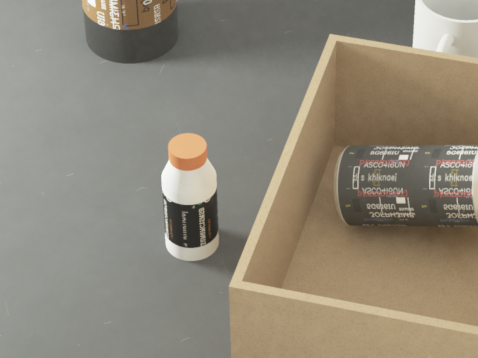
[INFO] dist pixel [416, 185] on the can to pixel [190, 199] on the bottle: 18 cm
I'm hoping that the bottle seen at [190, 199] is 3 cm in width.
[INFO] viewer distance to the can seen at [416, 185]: 139 cm
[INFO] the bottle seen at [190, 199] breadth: 4 cm
